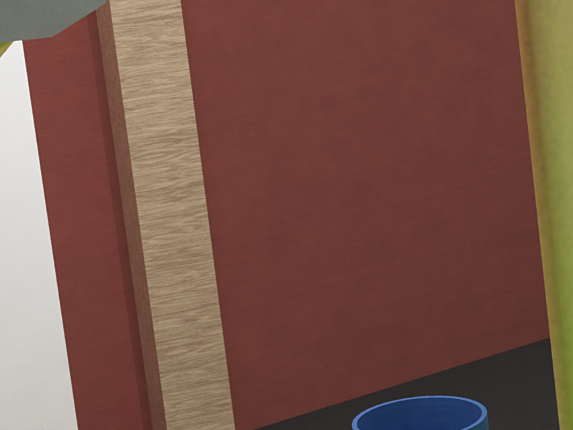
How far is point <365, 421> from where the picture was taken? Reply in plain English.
The camera depth at point <365, 421> is 1.41 meters.

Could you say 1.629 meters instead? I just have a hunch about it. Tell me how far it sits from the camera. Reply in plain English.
Relative to the camera, point <365, 421> sits at a depth of 1.41 meters.

